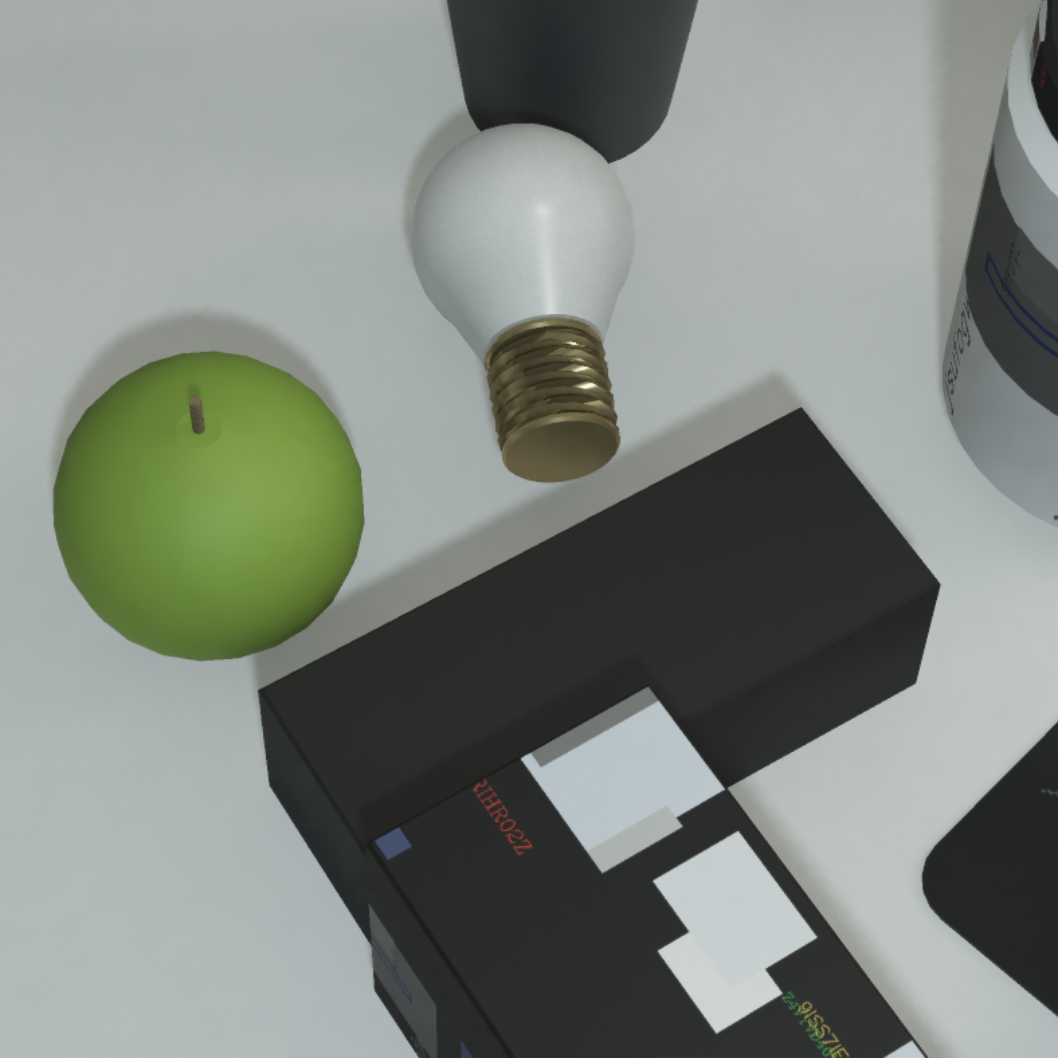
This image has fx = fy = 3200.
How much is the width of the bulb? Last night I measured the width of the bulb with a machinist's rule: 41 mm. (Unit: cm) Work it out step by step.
Actual size ≈ 4.1 cm (given)
No estimate is needed, so the answer is 4.1 cm.
